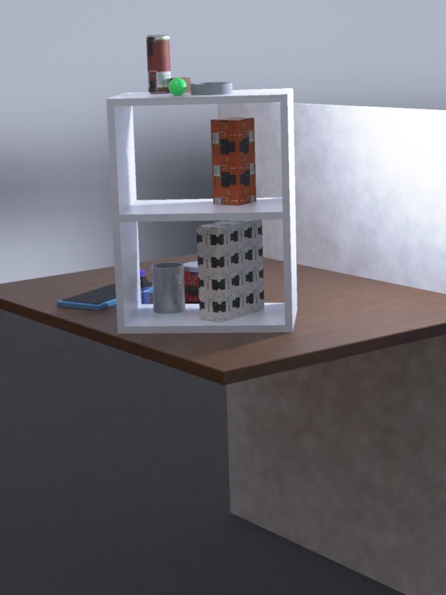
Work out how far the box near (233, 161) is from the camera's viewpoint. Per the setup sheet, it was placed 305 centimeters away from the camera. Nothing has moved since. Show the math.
Depth ≈ 305.0 cm, as given
There's nothing to calculate: the depth is 305.0 cm.
